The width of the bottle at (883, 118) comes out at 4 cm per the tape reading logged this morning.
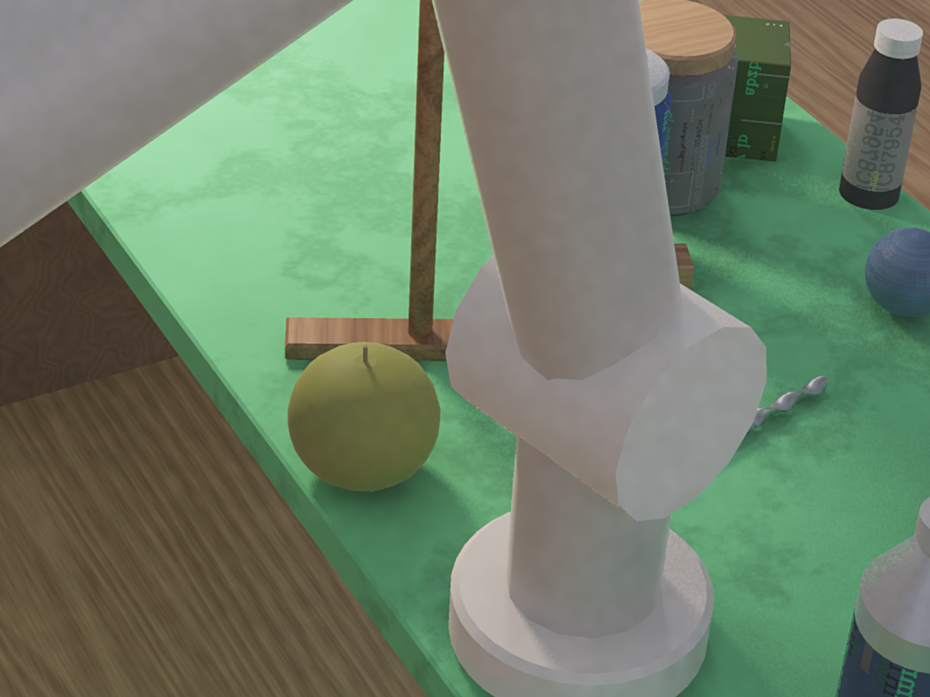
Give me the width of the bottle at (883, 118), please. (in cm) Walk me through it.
Actual span ≈ 4.0 cm, as given
Answer: 4.0 cm
